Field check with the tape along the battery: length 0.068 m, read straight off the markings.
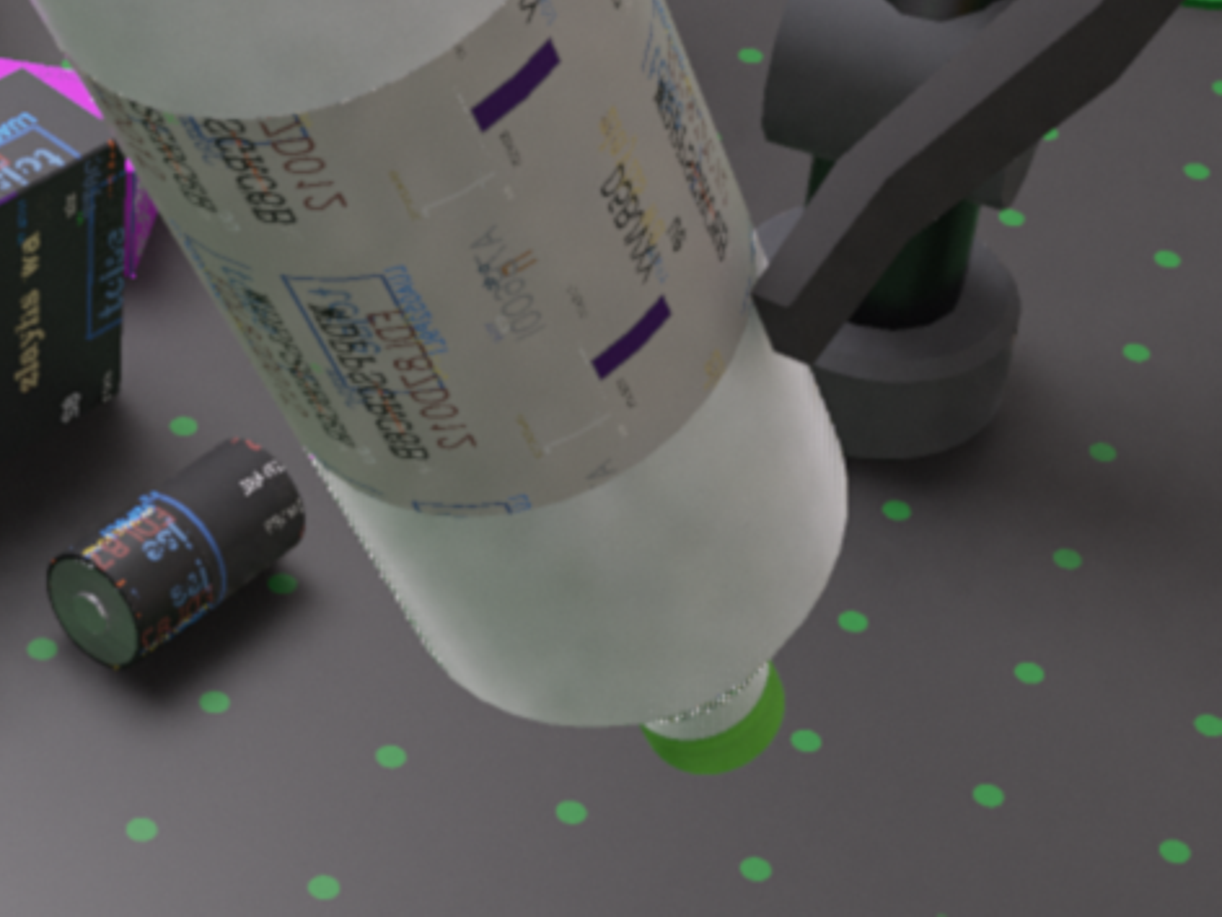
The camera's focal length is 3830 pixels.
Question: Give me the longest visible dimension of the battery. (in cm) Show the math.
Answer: True size ≈ 6.8 cm (given)
So the length is 6.8 cm.
